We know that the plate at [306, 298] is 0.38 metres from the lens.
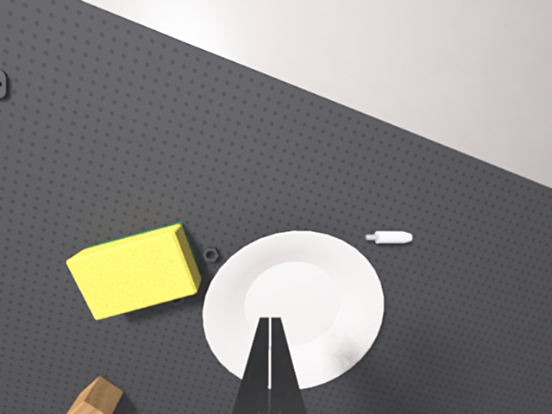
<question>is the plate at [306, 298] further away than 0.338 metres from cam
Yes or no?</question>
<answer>Yes.</answer>
